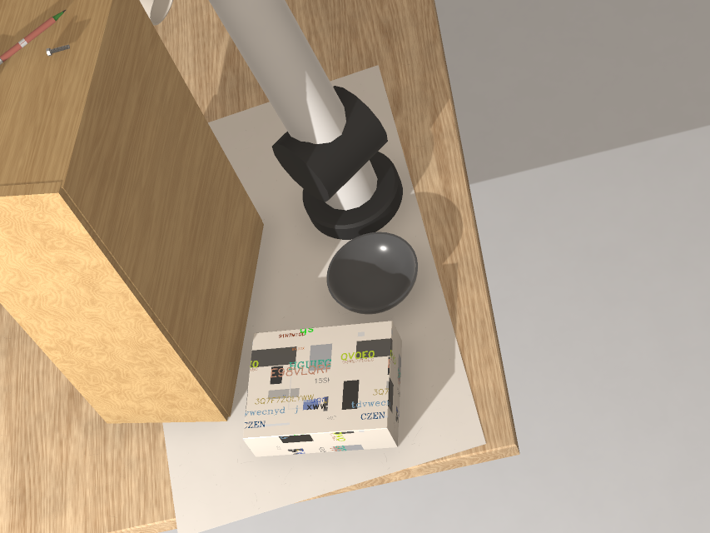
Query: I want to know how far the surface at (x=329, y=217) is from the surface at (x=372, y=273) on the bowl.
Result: 0.1 m
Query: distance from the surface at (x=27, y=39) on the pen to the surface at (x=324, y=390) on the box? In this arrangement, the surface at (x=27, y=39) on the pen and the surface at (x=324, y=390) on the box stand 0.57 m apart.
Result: 0.57 m
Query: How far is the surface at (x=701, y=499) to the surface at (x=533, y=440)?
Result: 0.3 m
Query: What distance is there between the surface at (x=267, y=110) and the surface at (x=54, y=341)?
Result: 0.58 m
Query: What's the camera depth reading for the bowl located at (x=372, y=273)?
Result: 2.01 m
